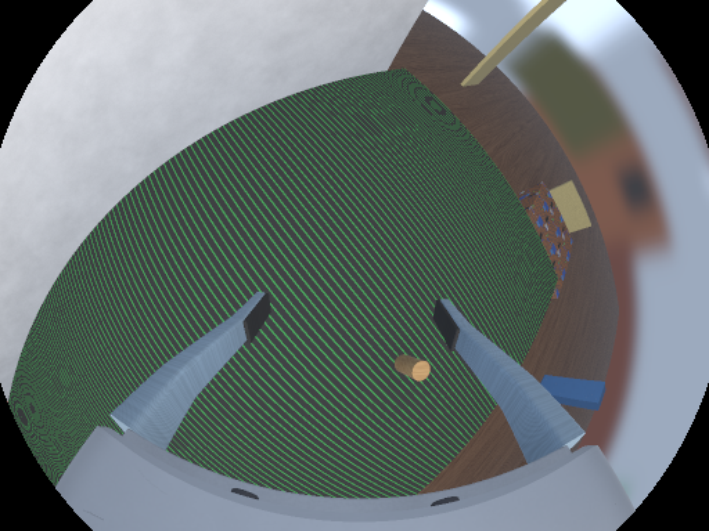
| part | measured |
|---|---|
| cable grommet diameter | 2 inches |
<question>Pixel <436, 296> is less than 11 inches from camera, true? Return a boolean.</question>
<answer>False</answer>
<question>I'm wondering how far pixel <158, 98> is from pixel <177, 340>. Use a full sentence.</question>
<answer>Measured point to point, pixel <177, 340> and pixel <158, 98> are 13 inches apart.</answer>
